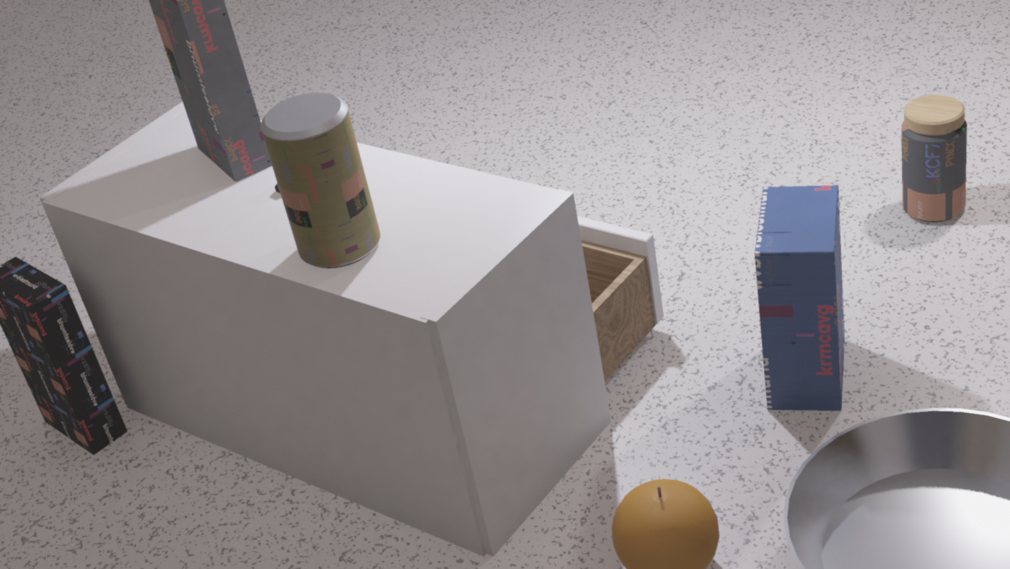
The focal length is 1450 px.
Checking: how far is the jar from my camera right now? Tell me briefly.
About 140.2 cm from the camera.
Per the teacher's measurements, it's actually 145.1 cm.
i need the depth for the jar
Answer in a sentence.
No need to estimate: it's 145.1 cm.
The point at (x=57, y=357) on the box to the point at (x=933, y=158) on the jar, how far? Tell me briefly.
87.3 cm
